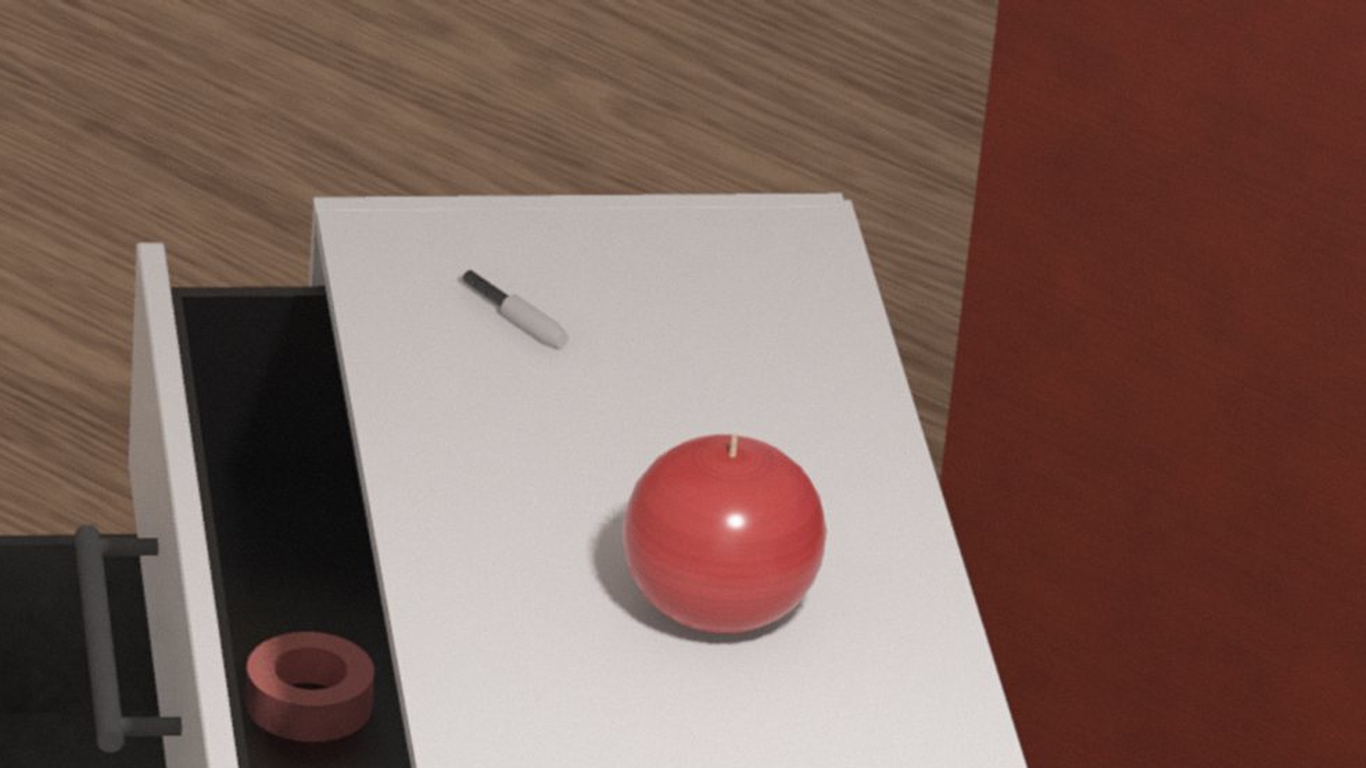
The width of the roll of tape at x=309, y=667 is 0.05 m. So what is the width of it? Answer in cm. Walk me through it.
Actual size = 5.0 cm (given)
There's nothing to calculate: the width is 5.0 cm.
